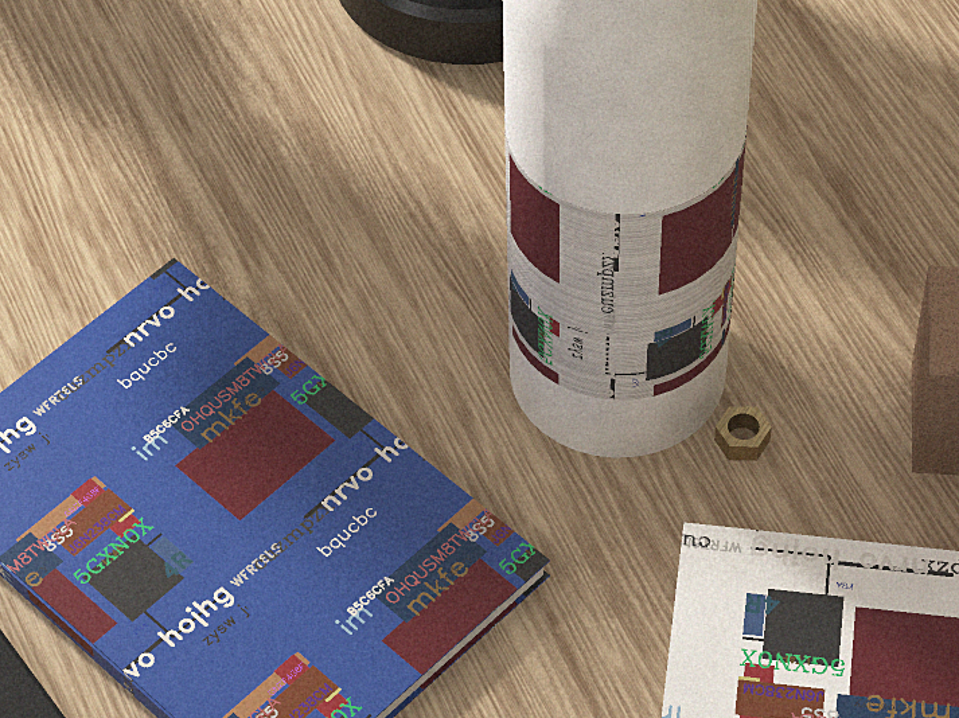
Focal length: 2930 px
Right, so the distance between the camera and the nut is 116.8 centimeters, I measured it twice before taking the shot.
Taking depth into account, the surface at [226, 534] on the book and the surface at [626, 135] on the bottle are 24.4 centimeters apart.
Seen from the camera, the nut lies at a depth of 116.8 centimeters.
